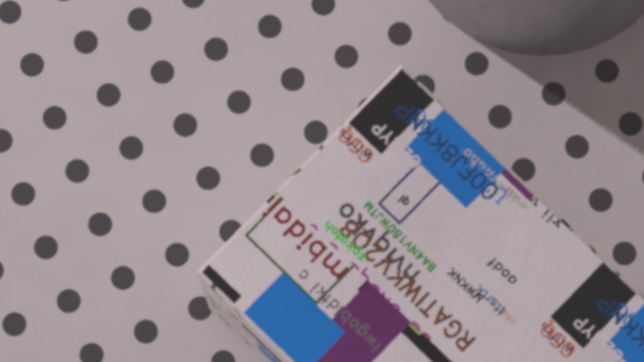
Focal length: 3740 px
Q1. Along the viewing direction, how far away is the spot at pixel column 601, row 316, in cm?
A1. 81cm

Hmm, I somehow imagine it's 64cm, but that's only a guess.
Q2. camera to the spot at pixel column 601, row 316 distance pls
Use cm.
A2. 81cm

